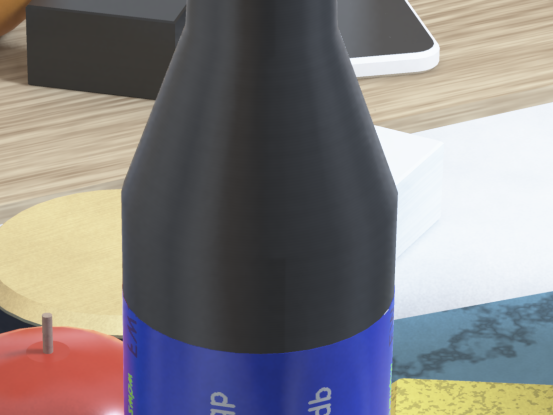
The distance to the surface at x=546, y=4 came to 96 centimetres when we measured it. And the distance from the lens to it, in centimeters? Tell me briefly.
The answer is 96 cm.

